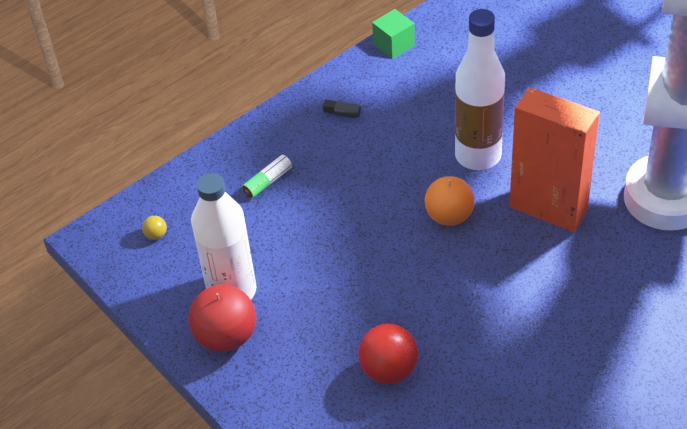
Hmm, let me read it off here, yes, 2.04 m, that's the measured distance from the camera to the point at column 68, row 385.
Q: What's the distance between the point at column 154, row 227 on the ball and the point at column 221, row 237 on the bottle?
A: 0.15 m
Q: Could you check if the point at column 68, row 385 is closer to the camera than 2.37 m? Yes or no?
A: Yes
